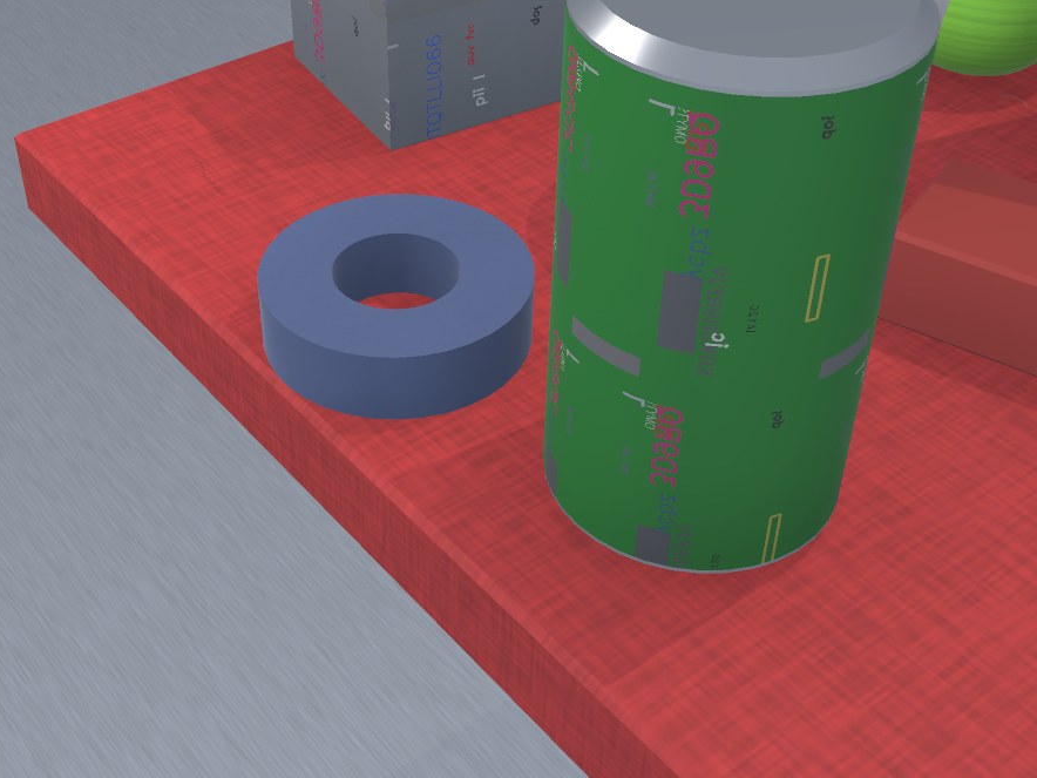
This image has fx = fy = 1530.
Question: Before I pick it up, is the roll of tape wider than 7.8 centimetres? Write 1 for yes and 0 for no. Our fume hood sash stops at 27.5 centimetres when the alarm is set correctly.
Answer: 0.

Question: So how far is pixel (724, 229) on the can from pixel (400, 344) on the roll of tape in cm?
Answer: 10.9

